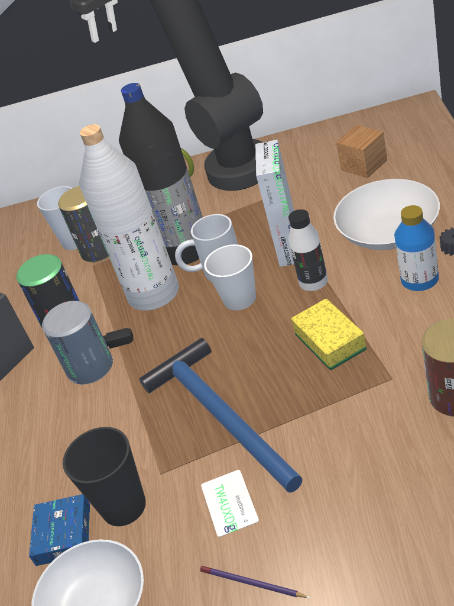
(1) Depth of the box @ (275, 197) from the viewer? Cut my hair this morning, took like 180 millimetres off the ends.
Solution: 1336 millimetres
